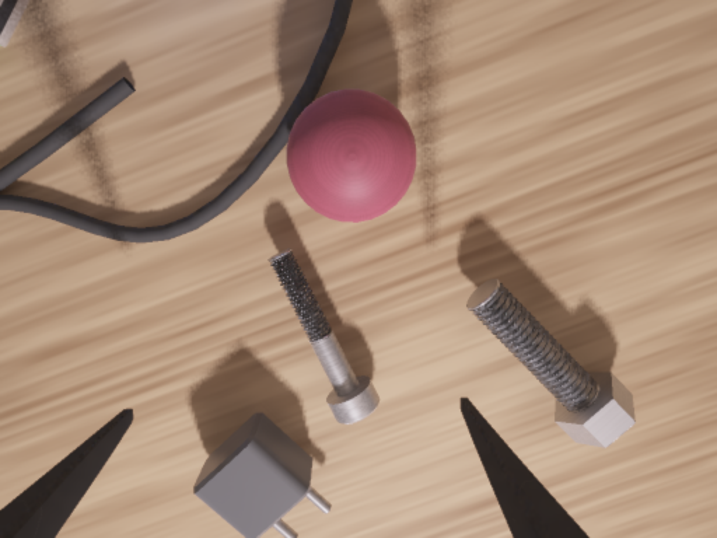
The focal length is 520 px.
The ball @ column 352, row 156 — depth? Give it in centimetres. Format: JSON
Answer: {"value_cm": 15.1}
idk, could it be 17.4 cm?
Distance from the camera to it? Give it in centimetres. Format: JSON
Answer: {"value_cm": 15.1}
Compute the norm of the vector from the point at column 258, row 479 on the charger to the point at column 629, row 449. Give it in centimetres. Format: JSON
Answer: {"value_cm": 15.4}
